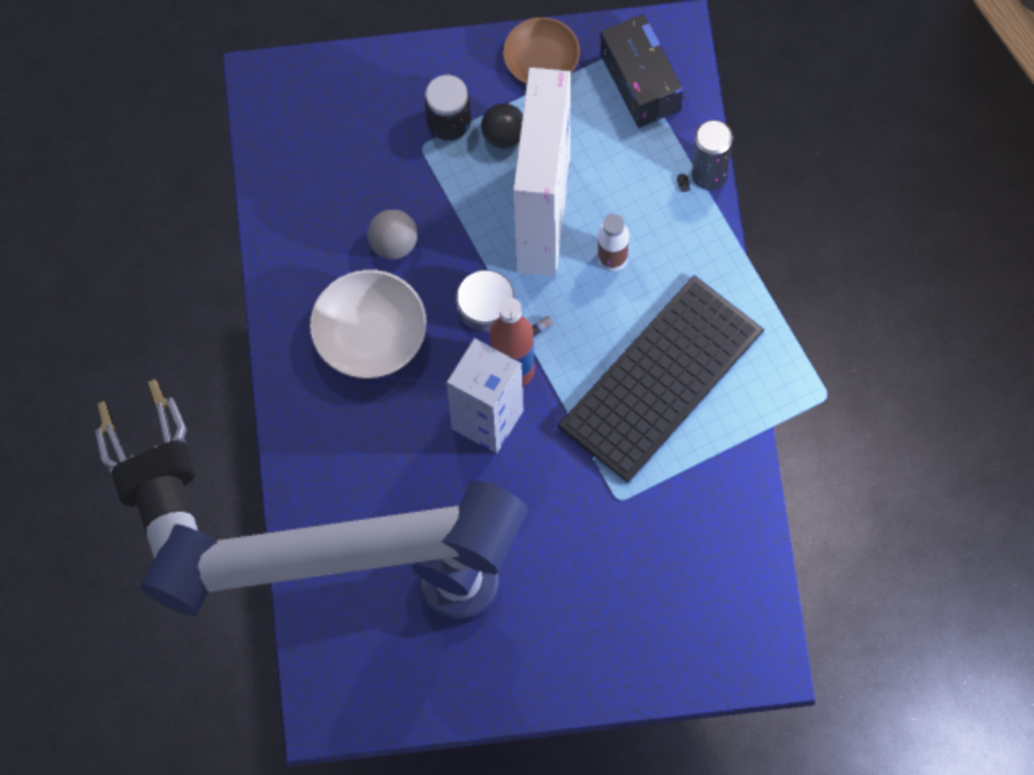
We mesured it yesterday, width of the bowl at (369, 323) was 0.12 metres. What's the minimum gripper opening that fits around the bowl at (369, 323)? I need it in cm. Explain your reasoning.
Actual span = 12.0 cm, as given
No estimate is needed, so the answer is 12.0 cm.
